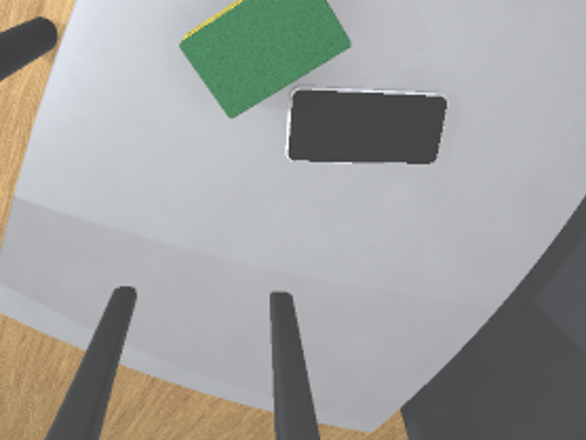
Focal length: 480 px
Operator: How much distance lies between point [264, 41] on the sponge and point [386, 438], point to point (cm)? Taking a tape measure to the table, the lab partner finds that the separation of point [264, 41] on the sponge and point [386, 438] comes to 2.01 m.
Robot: 201 centimetres
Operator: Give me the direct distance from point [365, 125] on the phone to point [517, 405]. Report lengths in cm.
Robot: 45.5 centimetres
